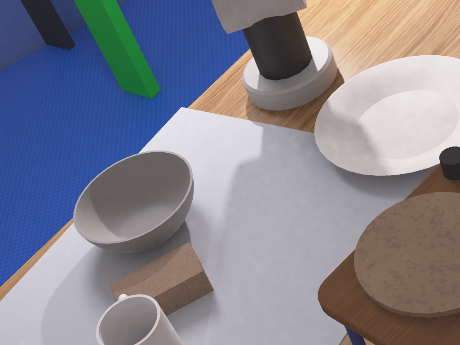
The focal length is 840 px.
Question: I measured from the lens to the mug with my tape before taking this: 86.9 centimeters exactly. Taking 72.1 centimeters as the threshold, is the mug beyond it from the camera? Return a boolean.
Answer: true

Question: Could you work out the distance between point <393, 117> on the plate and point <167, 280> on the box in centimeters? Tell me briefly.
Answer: Straight line: 35.5 centimeters.

